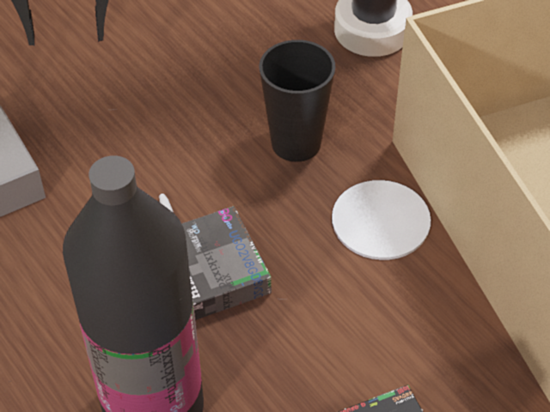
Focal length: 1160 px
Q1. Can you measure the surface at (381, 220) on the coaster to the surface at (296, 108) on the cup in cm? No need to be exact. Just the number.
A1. 14

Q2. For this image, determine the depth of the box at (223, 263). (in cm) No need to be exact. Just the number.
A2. 107

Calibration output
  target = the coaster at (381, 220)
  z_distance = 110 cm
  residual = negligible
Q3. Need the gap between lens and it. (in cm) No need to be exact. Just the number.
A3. 110

